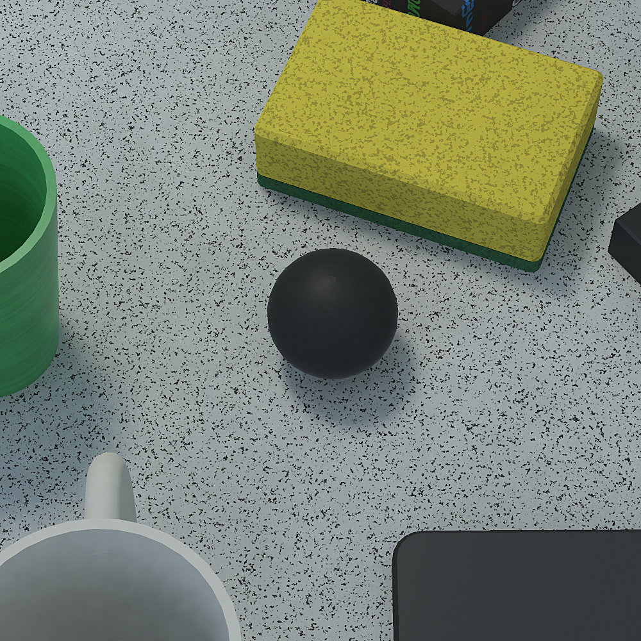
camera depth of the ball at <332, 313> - 59.1 cm
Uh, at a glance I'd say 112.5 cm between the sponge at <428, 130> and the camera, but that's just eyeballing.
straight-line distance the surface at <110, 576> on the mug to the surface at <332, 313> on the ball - 12 cm
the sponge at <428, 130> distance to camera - 63.5 cm
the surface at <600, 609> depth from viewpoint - 57.4 cm
